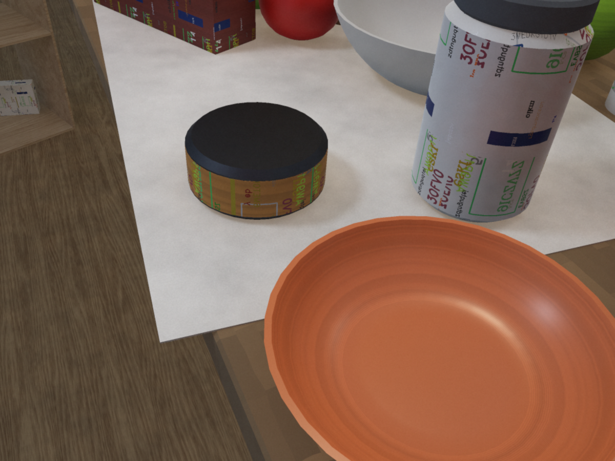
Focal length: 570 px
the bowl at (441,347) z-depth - 263mm
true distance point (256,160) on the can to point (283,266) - 61mm
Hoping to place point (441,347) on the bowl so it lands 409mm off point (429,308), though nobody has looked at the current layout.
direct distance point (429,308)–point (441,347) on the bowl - 24mm
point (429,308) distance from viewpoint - 282mm
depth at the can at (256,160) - 317mm
